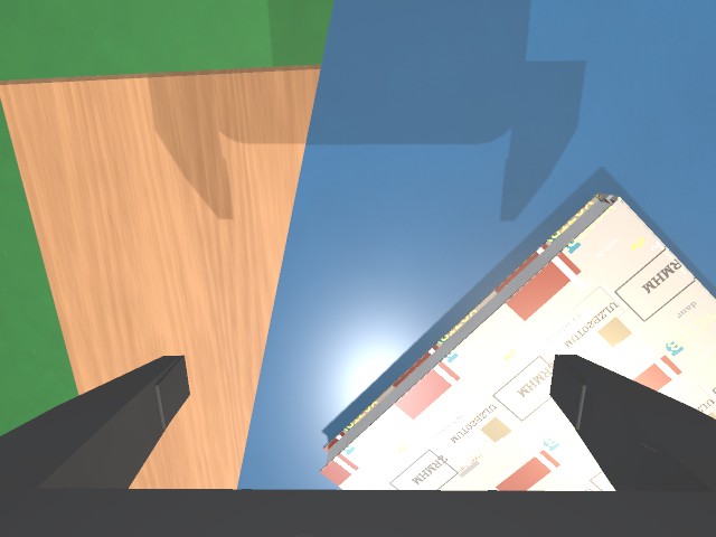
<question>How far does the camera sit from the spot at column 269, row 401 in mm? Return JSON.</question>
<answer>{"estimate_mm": 195}</answer>
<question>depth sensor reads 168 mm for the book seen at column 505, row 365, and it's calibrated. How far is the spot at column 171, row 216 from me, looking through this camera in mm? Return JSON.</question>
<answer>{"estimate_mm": 172}</answer>
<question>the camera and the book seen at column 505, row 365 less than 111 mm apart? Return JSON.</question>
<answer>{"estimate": false}</answer>
